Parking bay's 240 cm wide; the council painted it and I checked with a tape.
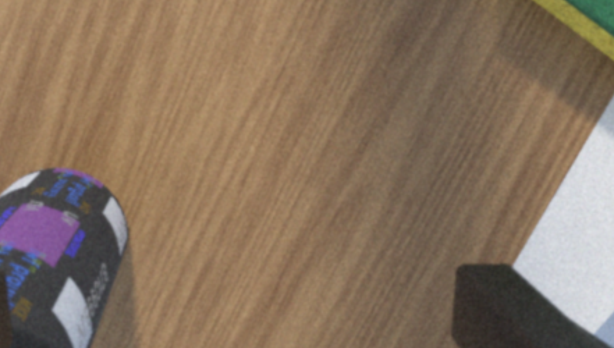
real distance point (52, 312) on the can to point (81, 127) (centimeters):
10
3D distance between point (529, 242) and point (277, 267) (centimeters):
11
